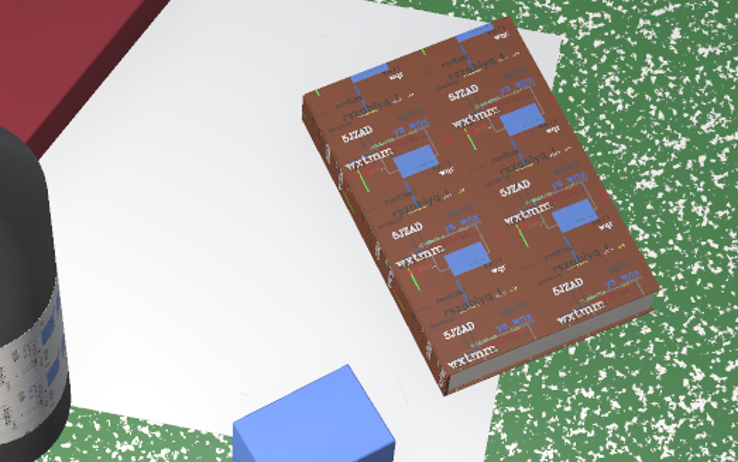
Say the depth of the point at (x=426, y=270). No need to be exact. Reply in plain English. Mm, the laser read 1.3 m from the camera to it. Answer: The camera is 1.3 m from the point at (x=426, y=270).
